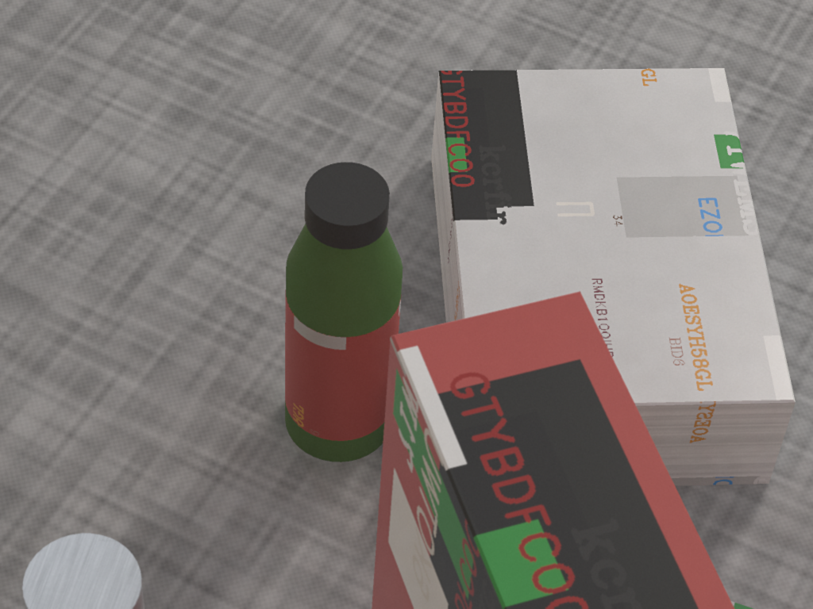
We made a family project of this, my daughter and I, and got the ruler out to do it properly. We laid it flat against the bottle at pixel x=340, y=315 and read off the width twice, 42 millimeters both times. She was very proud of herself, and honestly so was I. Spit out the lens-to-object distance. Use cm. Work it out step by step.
Actual span = 4.2 cm (given)
Edge pixels: (285, 310), (400, 313)
Apparent span = √((400 - 285)² + (313 - 310)²) = 115 px
Focal length ≈ 2130 px
Distance from the camera = focal length × actual span / apparent span = 2130 × 4.2 / 115 = 77.8 cm
